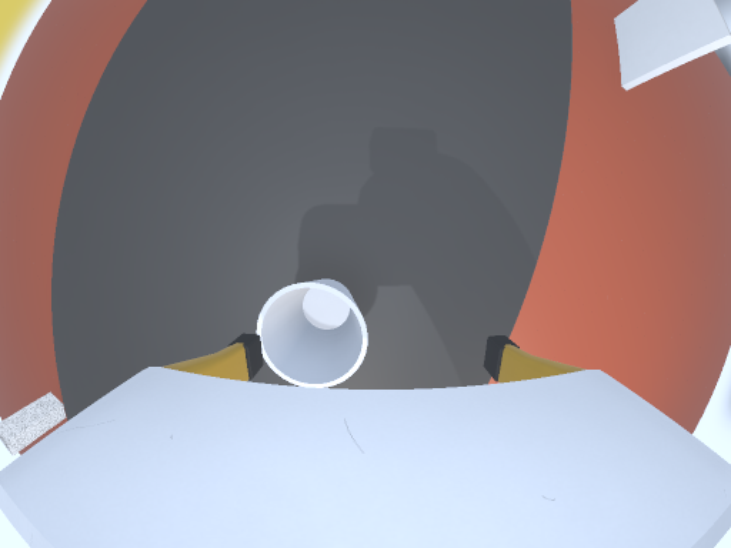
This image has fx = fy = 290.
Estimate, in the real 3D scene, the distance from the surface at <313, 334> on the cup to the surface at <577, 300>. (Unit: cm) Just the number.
139.3

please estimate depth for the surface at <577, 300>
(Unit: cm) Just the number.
112.1

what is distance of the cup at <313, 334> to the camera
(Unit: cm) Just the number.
22.3

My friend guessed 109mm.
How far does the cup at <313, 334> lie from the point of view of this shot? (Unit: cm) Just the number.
22.3

